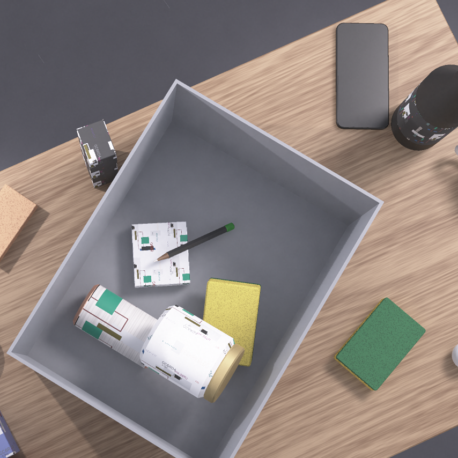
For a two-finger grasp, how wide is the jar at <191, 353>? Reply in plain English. 12 cm, roughly.
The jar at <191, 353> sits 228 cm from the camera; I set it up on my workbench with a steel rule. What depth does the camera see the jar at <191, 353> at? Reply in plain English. The depth is 228 cm.
